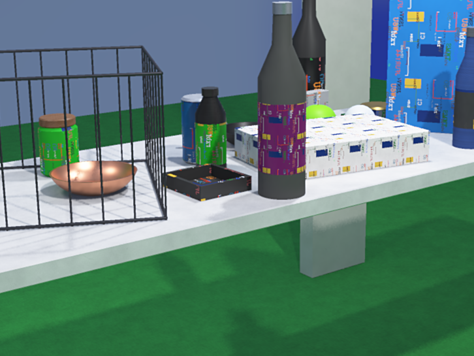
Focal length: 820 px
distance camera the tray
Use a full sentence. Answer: Along the camera's viewing axis, the tray is 1.41 m out.
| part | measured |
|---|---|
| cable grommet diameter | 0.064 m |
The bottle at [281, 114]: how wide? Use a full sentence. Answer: The span of the bottle at [281, 114] from edge to edge is 0.07 m.
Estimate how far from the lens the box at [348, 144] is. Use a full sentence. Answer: Relative to the camera, the box at [348, 144] sits at a depth of 1.42 m.
